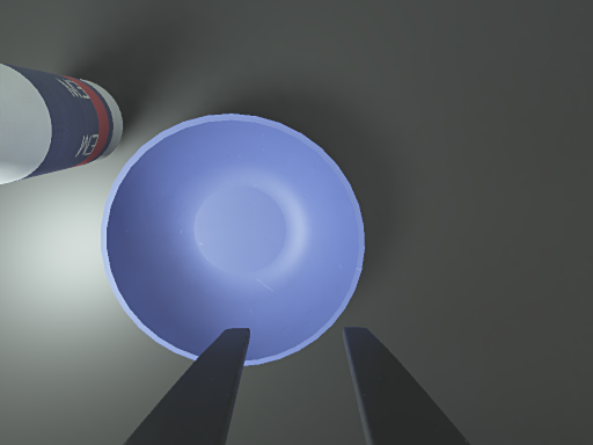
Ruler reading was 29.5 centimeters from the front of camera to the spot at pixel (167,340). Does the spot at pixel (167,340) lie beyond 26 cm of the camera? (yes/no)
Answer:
yes
